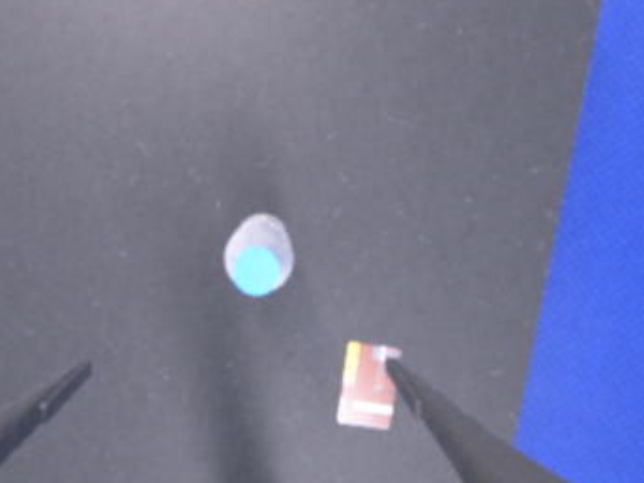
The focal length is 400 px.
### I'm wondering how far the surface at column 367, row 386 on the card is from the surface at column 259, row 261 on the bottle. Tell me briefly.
Straight line: 24.8 cm.

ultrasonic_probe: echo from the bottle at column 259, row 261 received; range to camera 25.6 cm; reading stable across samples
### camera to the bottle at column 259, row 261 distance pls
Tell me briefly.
That's 25.6 cm.

